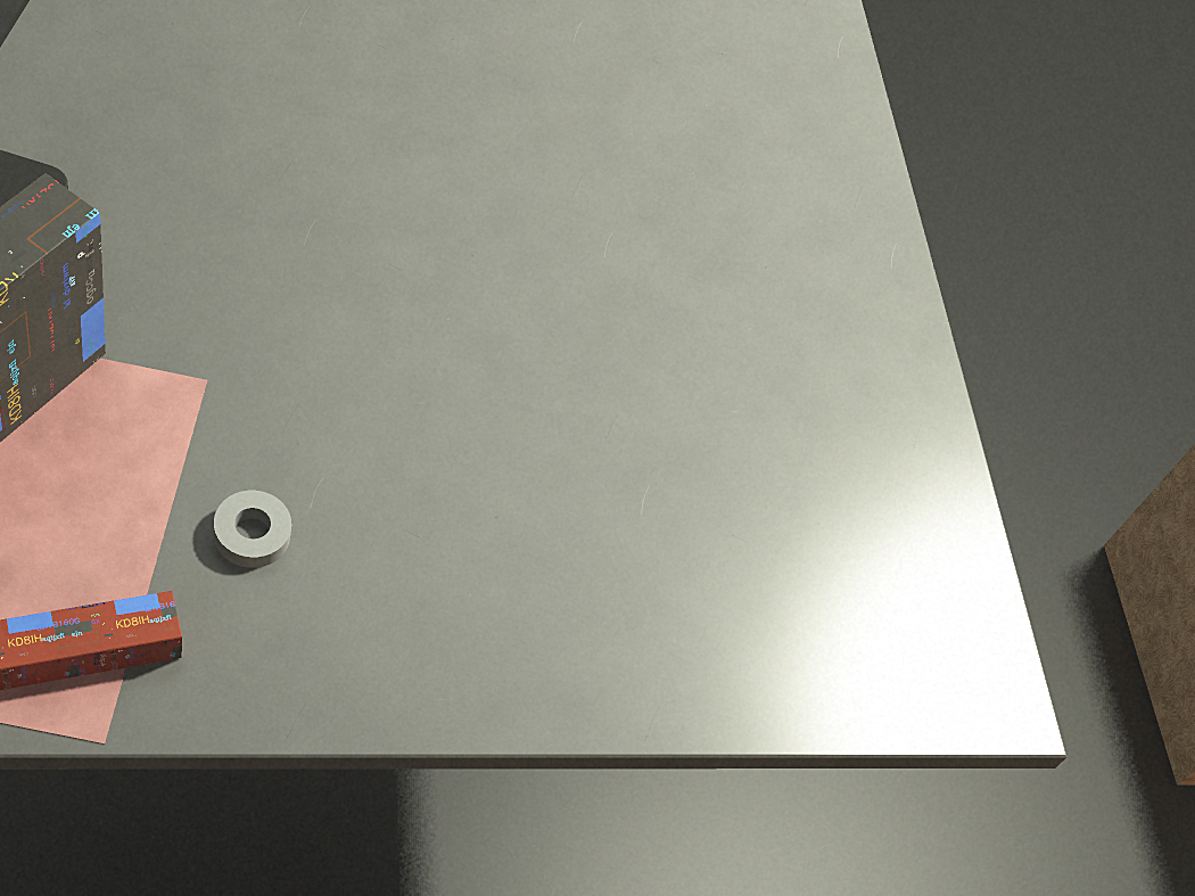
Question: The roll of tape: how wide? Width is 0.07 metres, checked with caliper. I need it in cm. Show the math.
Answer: Actual span ≈ 7.0 cm (from the question)
No estimate is needed, so the answer is 7.0 cm.
